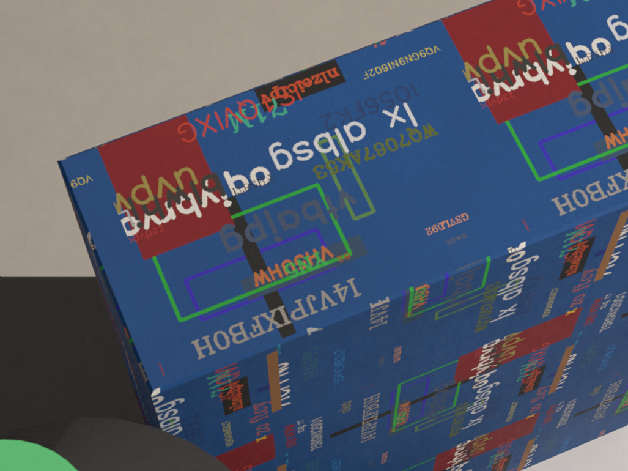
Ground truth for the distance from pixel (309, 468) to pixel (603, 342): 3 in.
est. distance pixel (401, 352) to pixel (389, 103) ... 2 in
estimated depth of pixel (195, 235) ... 11 in
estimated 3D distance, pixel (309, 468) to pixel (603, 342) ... 3 in
